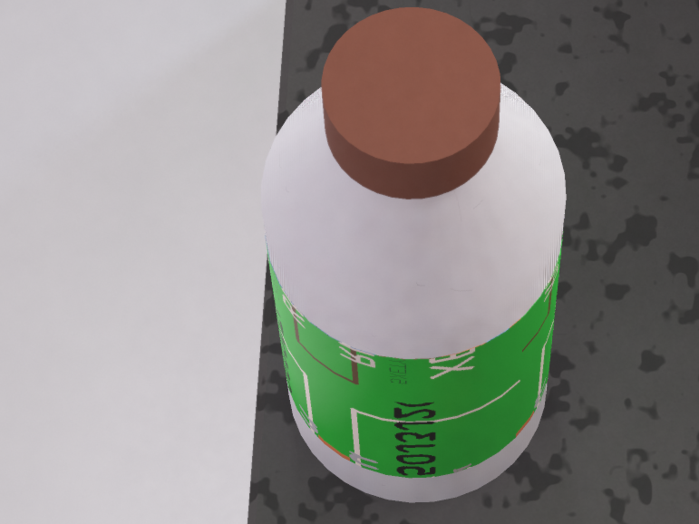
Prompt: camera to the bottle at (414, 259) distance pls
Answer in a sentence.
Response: The camera is separated from the bottle at (414, 259) by 42.3 centimetres.

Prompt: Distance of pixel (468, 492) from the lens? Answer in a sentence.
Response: The depth of pixel (468, 492) is 51.3 centimetres.

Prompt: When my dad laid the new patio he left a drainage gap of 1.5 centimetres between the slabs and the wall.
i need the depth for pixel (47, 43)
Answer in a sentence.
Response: Relative to the camera, pixel (47, 43) sits at a depth of 150.6 centimetres.

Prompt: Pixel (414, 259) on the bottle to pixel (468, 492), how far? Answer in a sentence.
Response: From pixel (414, 259) on the bottle to pixel (468, 492) it is 10.3 centimetres.

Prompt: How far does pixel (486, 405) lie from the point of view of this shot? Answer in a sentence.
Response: The camera sees pixel (486, 405) at a depth of 47.2 centimetres.

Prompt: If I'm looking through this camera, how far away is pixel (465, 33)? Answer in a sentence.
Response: Pixel (465, 33) has a depth from the camera of 41.2 centimetres.

